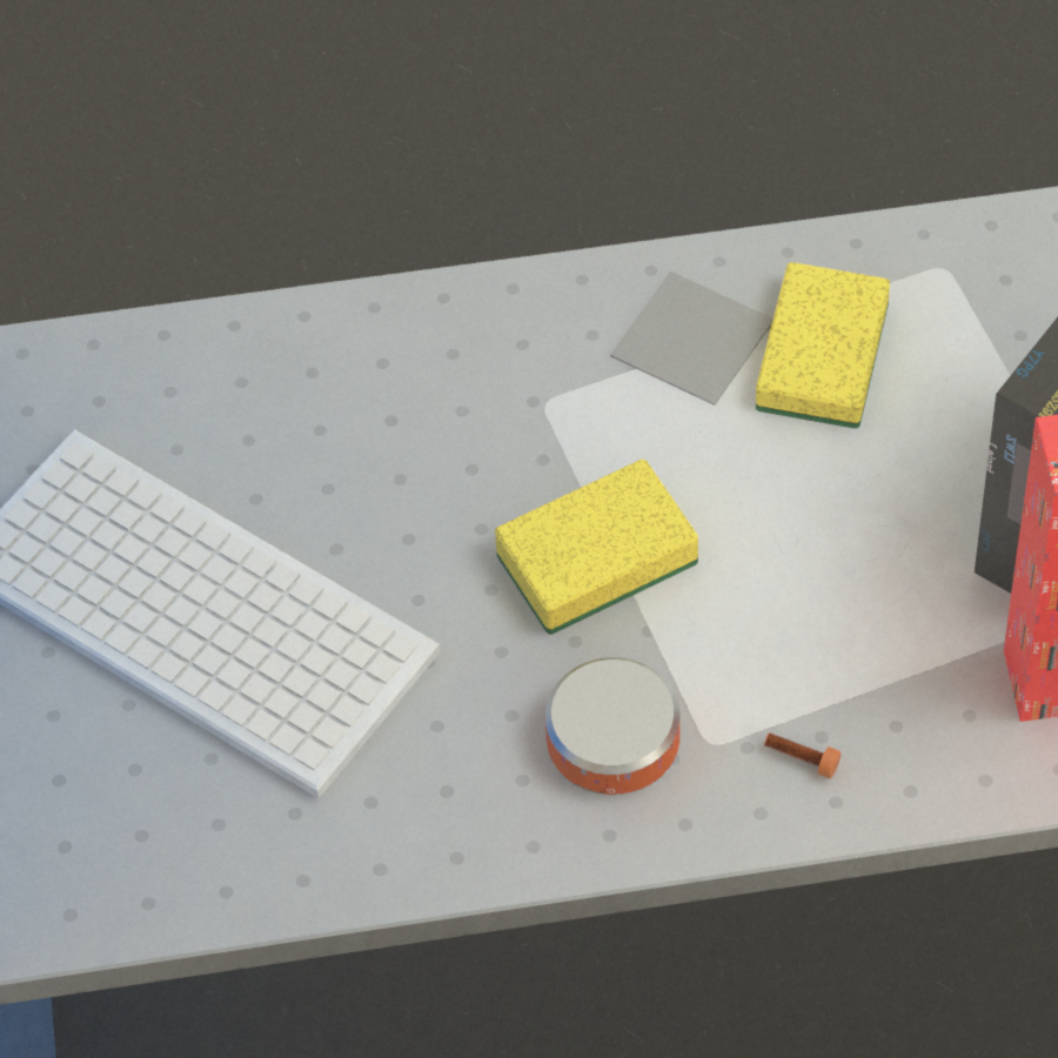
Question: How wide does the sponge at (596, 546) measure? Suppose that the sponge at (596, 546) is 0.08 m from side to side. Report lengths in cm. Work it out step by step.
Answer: True span: about 8.0 cm (from the question)
So the width is 8.0 cm.
